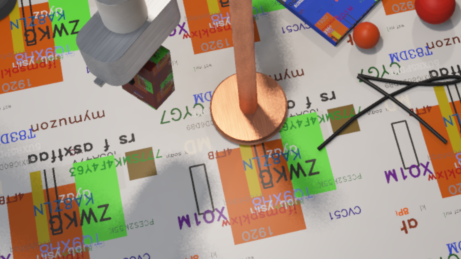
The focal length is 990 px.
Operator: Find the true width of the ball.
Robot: 0.04 m
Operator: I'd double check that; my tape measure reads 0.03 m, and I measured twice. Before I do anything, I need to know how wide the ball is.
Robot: 0.03 m
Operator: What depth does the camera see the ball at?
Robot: 1.12 m
